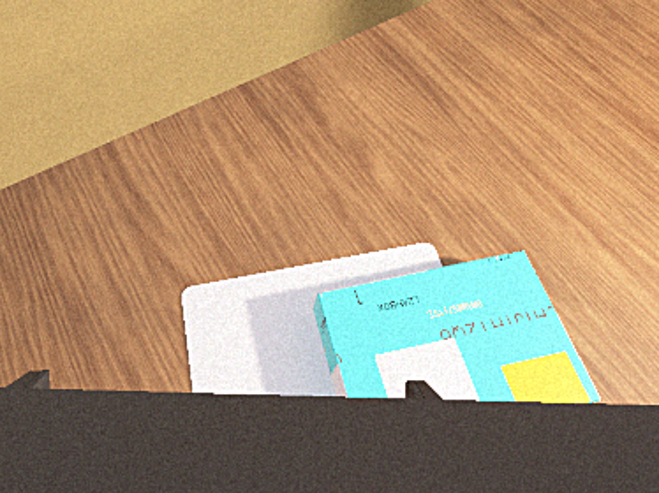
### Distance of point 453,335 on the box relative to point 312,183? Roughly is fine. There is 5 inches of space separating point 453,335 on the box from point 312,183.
It comes to 5 inches.

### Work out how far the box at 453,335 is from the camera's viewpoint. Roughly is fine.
The depth is 11 inches.

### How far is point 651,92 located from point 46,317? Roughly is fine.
It comes to 17 inches.

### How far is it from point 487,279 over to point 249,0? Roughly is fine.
39 inches

